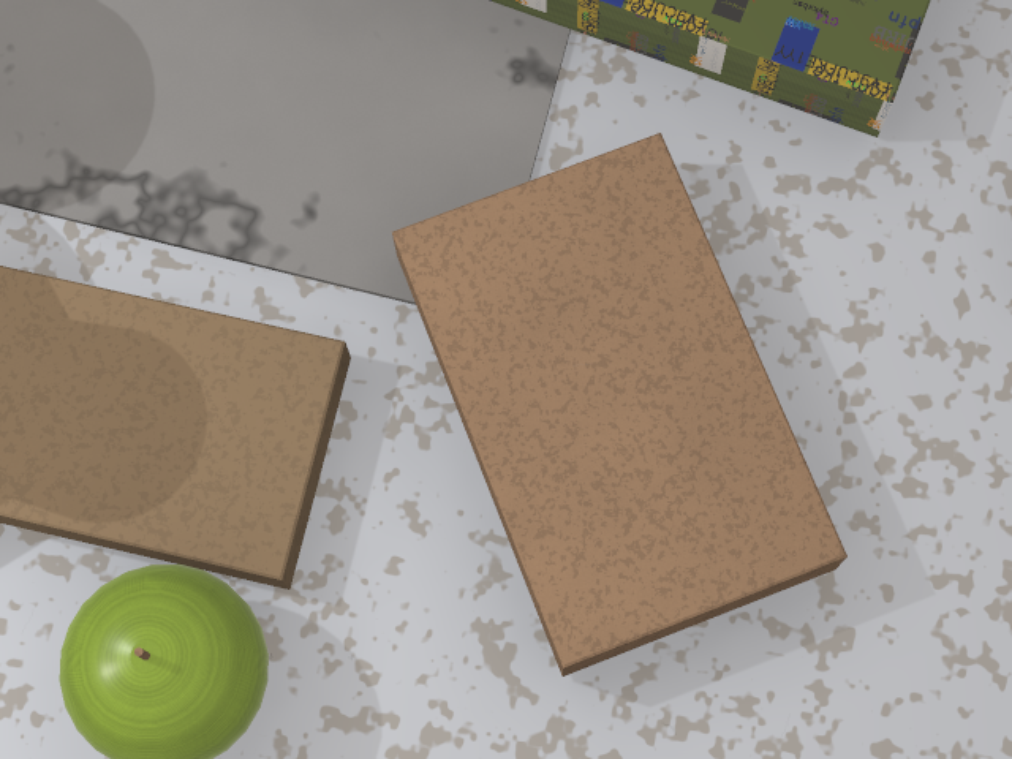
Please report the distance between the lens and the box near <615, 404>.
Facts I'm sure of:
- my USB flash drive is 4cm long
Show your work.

Real size ≈ 15.1 cm
Opposite edges: (533, 179), (706, 621)
Size in pixels = √((706 − 533)² + (621 − 179)²) = 475 px
Focal length ≈ 1890 px
Distance = focal length × real size ÷ size in pixels = 1890 × 15.1 ÷ 475 = 60.1 cm
